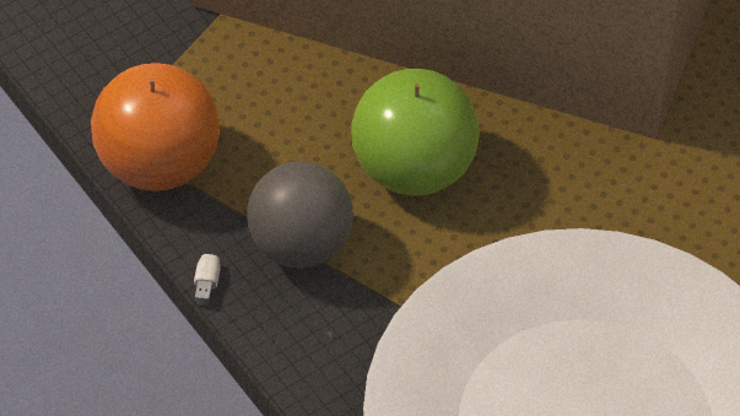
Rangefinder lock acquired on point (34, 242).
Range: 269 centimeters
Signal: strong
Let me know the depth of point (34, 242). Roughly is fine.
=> 269 centimeters
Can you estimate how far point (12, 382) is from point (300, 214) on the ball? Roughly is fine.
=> 95 centimeters
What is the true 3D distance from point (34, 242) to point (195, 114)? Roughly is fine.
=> 97 centimeters
